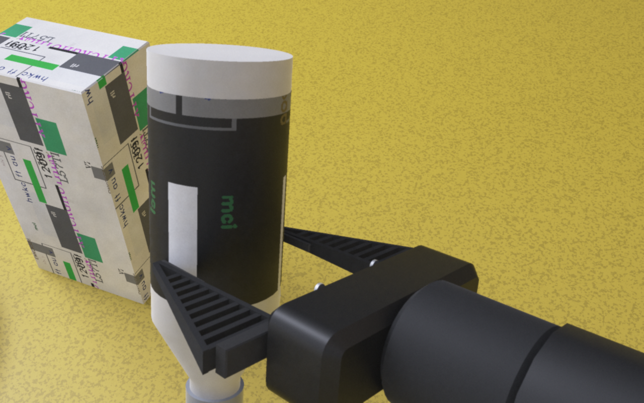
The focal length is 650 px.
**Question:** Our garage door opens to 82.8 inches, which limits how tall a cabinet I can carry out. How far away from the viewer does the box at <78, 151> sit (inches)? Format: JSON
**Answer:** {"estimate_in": 14.9}

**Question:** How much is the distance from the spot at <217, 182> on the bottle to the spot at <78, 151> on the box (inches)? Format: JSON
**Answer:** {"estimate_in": 5.8}

